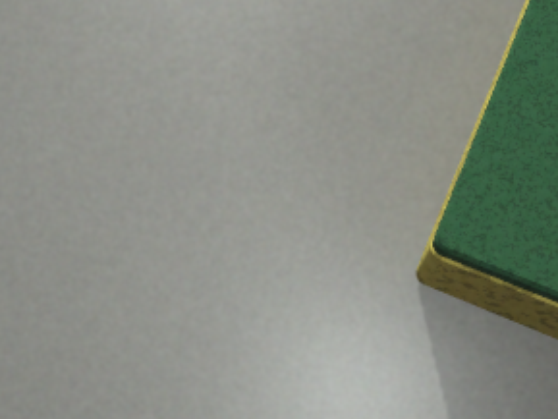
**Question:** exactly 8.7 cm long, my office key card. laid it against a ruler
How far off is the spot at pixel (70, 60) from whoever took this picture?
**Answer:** 24 cm

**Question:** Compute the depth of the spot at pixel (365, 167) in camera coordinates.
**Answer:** 22 cm

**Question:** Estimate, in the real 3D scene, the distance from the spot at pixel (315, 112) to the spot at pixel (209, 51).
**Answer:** 4 cm

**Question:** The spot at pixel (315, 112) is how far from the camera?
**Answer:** 23 cm

